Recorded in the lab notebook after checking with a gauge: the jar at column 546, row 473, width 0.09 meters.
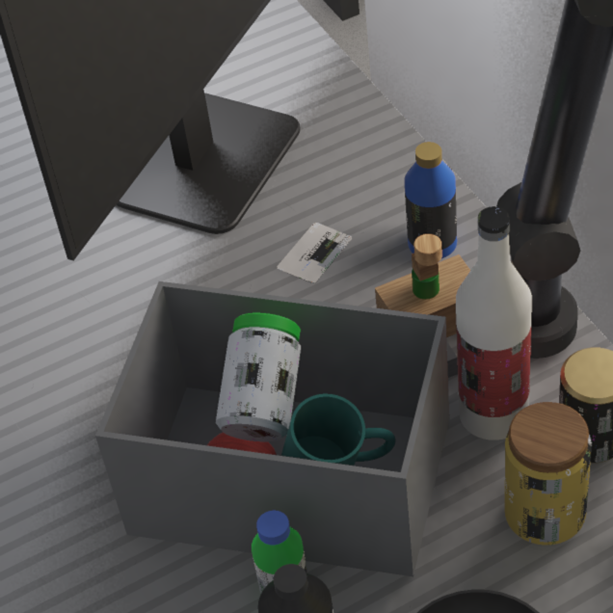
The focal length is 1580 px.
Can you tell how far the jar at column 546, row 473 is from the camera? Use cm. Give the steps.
Actual size = 9.0 cm (your figure)
Edges: (505, 473), (589, 473)
Apparent size = 589 - 505 = 84 px
Distance = focal length · actual size / apparent size = 1580 · 9.0 / 84 = 169.3 cm
